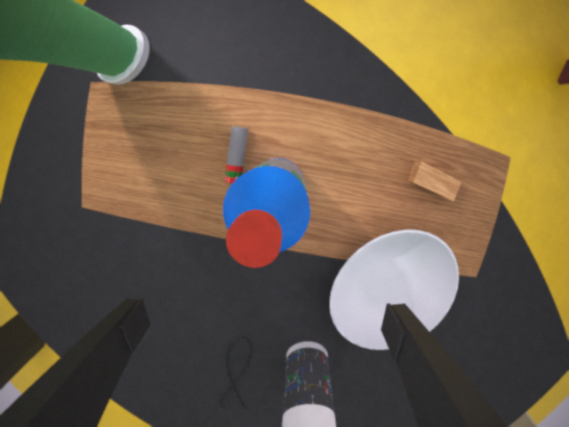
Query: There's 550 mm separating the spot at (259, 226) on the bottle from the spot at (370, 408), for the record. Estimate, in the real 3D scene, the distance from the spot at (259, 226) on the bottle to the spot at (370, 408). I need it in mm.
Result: It comes to 550 mm.
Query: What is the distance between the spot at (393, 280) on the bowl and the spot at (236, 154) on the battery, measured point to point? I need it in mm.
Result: 284 mm
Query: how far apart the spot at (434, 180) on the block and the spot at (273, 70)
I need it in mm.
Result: It comes to 252 mm.
